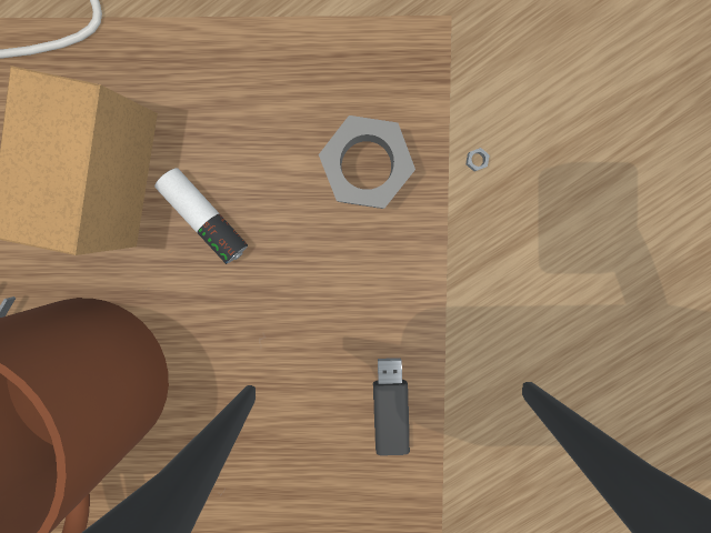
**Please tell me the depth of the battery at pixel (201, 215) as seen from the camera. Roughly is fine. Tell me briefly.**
Estimated at 9 inches.

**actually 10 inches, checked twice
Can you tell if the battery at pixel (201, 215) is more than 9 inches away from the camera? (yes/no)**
Yes.

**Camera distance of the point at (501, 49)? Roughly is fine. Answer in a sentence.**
That's 10 inches.

